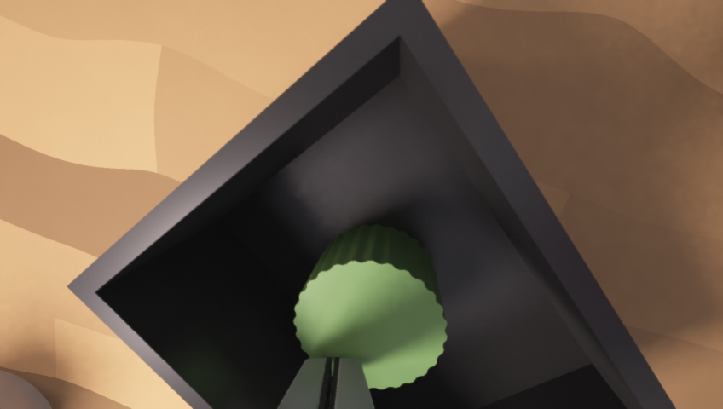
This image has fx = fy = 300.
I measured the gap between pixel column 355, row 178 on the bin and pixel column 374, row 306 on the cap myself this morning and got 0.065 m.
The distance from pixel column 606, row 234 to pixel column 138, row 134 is 0.261 m.
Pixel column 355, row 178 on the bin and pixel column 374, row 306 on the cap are 0.065 m apart.
